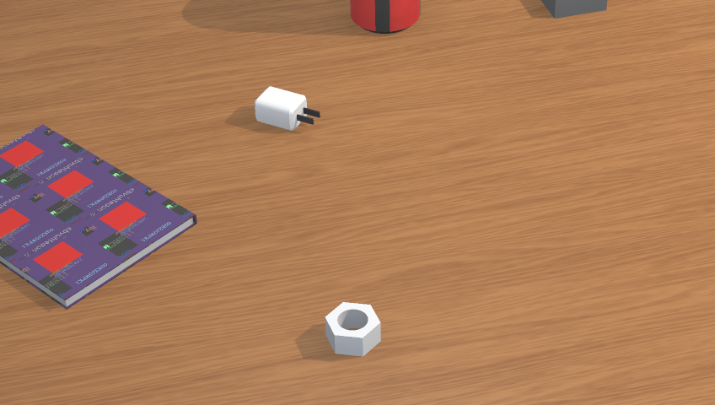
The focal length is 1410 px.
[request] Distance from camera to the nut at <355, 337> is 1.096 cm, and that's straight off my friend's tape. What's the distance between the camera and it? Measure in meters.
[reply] Roughly 1.096 m. The 1.096 cm figure must have the wrong number or unit.
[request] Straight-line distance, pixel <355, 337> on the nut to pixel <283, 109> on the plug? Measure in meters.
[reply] I get 0.316 m.
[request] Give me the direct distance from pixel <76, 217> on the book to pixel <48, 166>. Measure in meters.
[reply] They're about 0.084 m apart.
